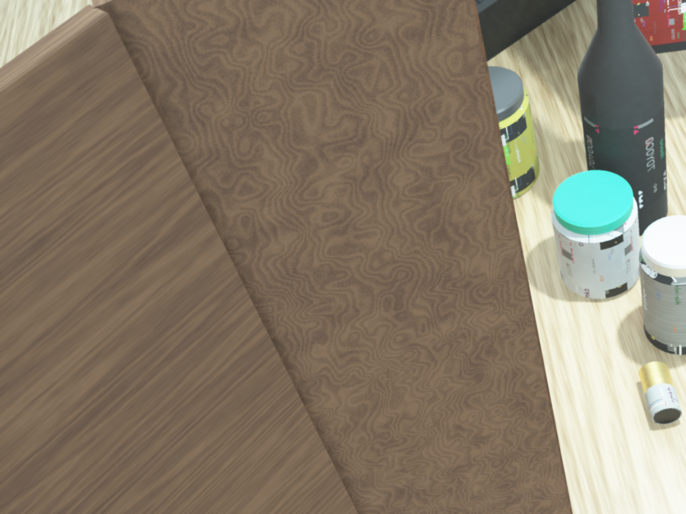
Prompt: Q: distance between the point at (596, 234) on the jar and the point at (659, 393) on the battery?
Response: 6in

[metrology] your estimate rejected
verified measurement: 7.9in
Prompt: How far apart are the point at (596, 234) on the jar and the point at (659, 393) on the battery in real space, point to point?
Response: 7.9in

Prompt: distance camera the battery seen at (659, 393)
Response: 47.3in

